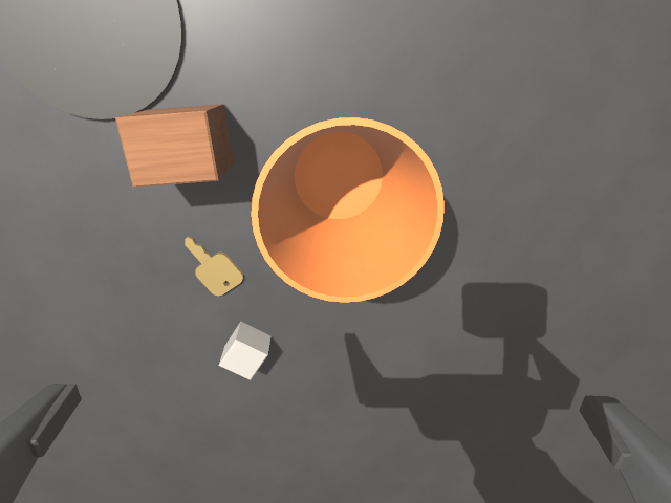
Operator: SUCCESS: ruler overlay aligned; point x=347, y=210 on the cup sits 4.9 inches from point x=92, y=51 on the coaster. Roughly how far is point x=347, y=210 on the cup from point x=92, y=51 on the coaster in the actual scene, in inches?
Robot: 4.9 inches
